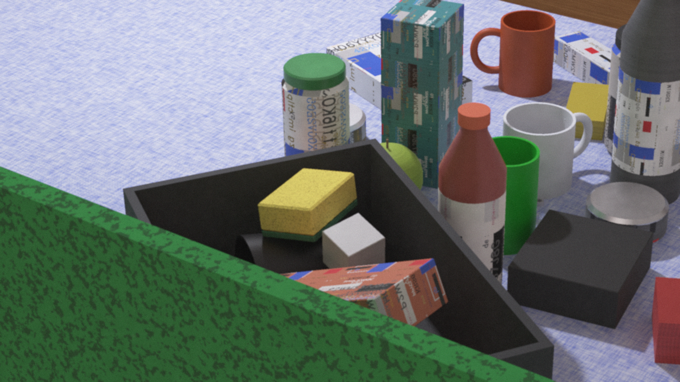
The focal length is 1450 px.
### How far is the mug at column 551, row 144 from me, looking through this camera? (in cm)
155.5 centimetres

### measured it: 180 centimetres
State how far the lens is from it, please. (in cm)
180 centimetres

